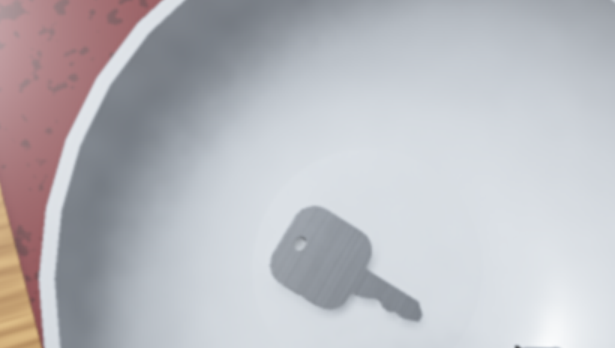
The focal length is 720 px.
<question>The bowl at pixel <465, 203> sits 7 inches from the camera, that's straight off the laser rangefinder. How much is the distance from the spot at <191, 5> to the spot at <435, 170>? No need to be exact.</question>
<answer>3 inches.</answer>
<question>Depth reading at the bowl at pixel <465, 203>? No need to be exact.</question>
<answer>7 inches.</answer>
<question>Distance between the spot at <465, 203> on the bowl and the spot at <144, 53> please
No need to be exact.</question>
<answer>3 inches.</answer>
